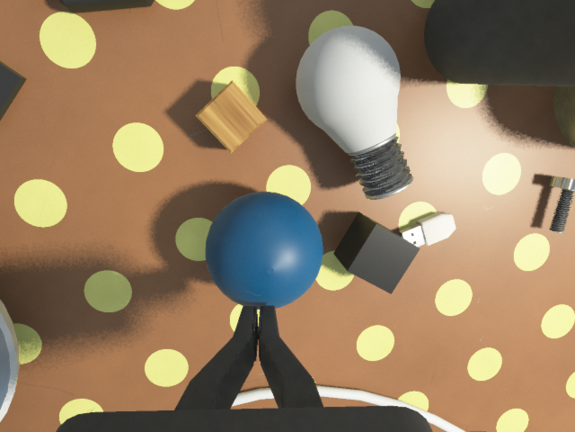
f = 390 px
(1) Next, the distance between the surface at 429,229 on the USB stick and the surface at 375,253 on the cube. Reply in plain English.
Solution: Around 4.5 cm, point to point.
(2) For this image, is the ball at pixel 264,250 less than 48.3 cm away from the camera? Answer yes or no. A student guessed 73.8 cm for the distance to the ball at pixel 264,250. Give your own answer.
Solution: Yes.
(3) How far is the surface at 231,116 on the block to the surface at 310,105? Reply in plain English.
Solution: I'd say 3.7 cm.
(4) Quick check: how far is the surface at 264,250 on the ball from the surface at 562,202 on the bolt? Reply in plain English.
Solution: I'd say 18.5 cm.
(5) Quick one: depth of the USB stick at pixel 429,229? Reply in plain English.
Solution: Depth: 22.4 cm.
